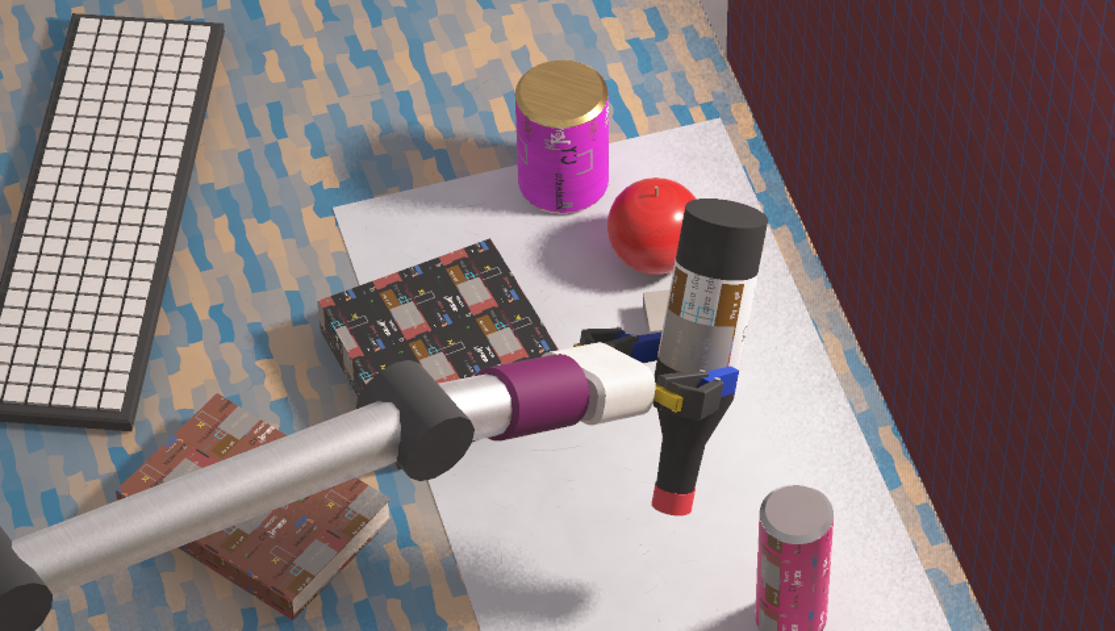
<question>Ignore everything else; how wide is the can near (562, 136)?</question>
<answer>About 0.07 m</answer>
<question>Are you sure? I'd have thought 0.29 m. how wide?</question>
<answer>About 0.07 m</answer>
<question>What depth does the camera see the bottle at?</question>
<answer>About 2.64 m</answer>
